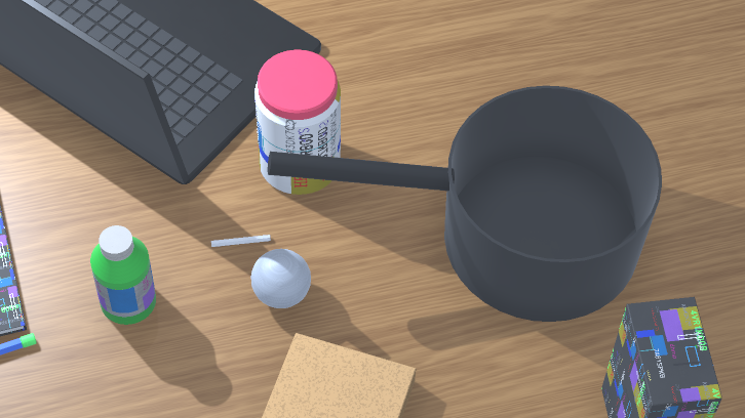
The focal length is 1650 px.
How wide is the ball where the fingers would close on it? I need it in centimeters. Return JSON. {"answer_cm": 5}
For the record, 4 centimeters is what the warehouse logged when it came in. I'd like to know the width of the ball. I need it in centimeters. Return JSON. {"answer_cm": 4}
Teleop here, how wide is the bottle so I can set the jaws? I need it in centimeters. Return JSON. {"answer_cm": 4}
